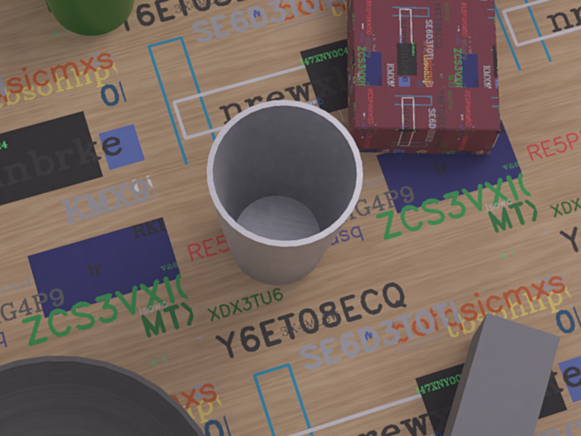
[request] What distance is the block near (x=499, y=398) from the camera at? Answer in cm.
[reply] 84.7
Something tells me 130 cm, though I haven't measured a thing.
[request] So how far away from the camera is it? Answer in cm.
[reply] 84.7
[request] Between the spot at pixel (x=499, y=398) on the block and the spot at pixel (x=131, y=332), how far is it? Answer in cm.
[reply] 21.3
